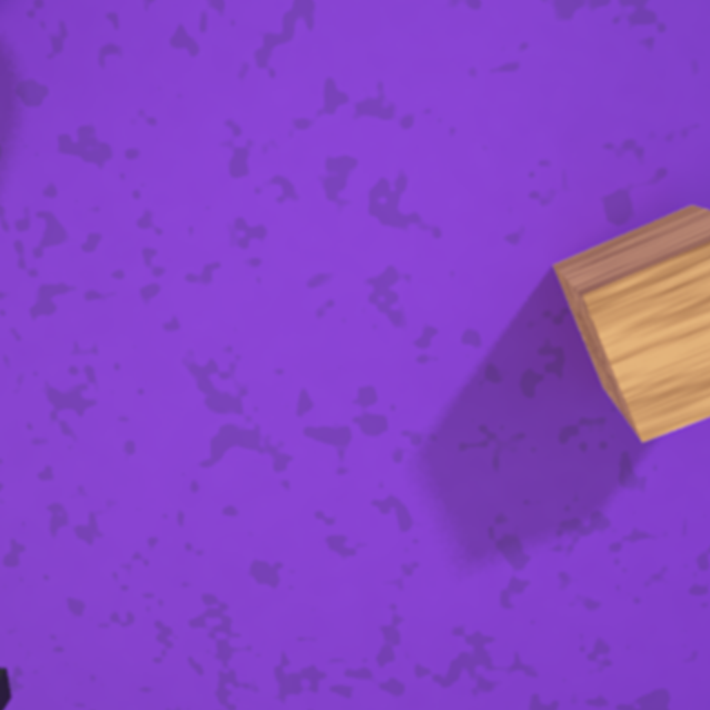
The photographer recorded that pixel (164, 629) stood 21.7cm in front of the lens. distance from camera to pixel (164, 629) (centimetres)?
21.7
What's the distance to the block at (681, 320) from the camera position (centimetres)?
14.9
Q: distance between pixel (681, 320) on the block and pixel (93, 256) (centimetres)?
13.2
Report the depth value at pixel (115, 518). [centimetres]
20.8
